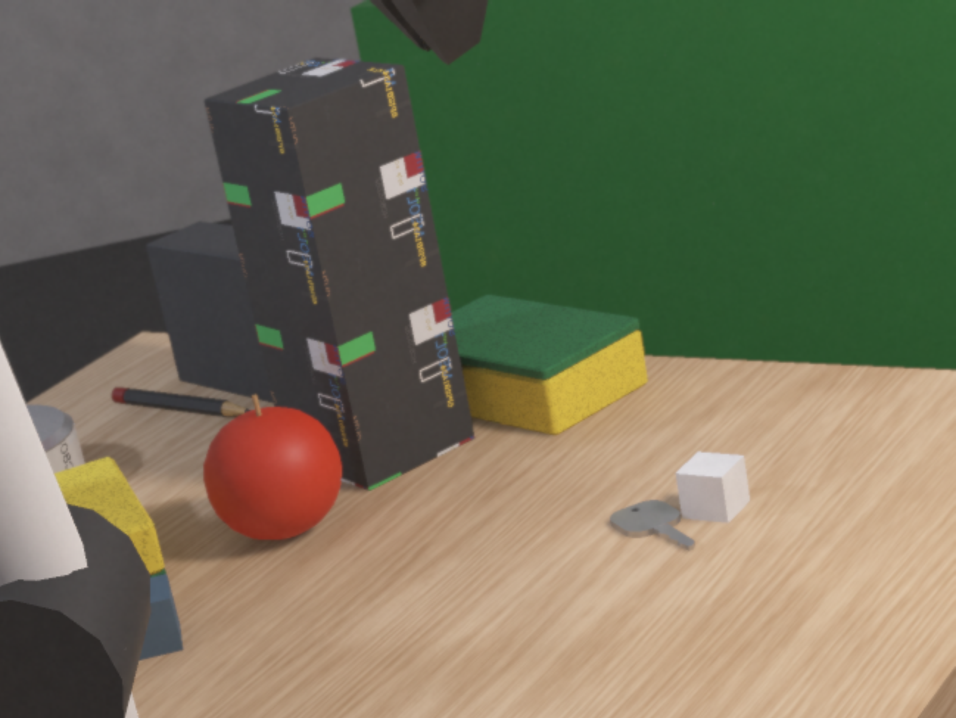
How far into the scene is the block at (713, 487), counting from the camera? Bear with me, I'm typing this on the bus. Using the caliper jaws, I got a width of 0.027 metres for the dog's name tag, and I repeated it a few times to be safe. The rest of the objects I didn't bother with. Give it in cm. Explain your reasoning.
Physical size ≈ 3.1 cm
Edge pixels: (678, 488), (747, 488)
Apparent size = 747 - 678 = 69 px
Focal length ≈ 2120 px
Distance from the camera = focal length * physical size / apparent size = 2120 * 3.1 / 69 = 95.2 cm
